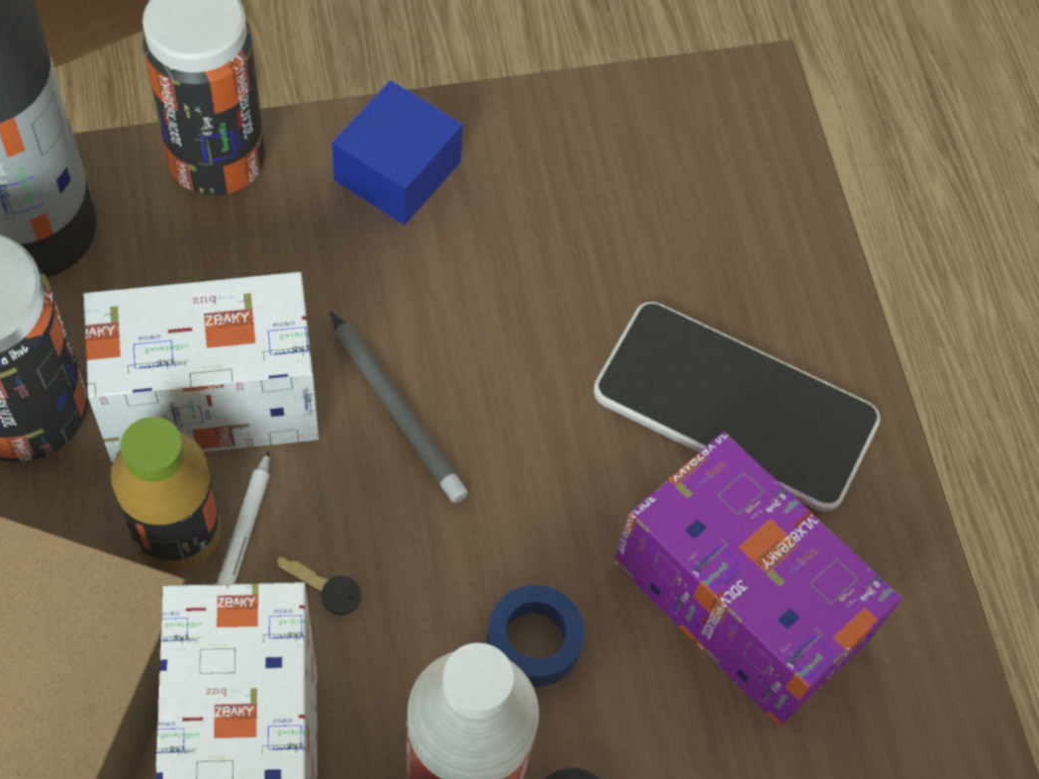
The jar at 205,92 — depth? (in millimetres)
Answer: 929 millimeters
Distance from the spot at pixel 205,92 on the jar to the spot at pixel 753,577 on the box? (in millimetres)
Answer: 397 millimeters
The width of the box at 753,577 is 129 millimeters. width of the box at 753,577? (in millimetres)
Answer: 129 millimeters
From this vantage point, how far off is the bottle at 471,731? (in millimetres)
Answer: 739 millimeters
